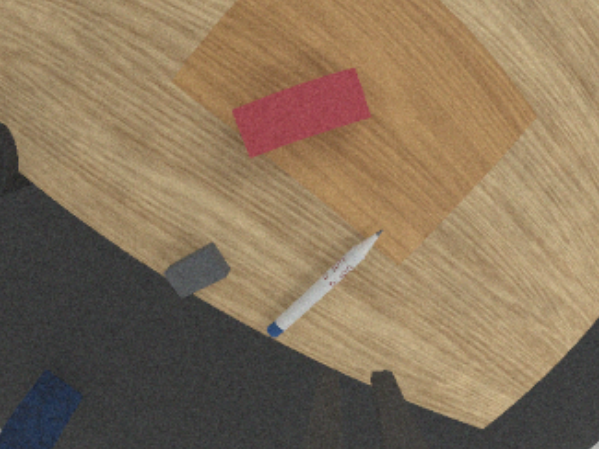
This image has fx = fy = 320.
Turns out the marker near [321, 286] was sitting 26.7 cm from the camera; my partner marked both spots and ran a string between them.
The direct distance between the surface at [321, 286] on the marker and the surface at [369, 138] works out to 12.6 cm.
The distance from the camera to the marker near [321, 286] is 26.7 cm.
